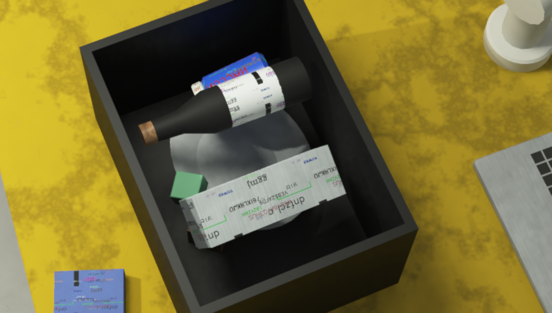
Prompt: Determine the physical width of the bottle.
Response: 0.06 m

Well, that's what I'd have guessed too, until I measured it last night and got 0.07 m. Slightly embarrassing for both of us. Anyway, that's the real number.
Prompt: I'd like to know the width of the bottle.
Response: 0.07 m

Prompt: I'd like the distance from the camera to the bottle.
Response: 1.99 m

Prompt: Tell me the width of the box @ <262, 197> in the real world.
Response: 0.08 m

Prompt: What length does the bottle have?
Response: 0.27 m

